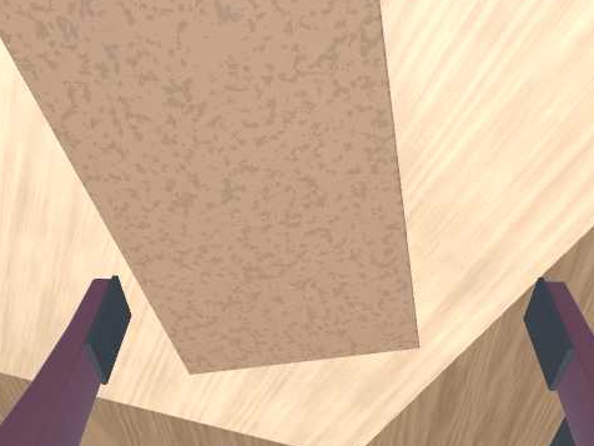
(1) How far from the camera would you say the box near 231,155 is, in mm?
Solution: 209
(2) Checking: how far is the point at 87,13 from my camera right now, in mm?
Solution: 176
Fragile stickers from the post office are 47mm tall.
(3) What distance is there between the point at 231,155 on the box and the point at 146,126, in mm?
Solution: 33
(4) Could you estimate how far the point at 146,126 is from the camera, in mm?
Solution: 202
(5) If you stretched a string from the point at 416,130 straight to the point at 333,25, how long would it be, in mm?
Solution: 124
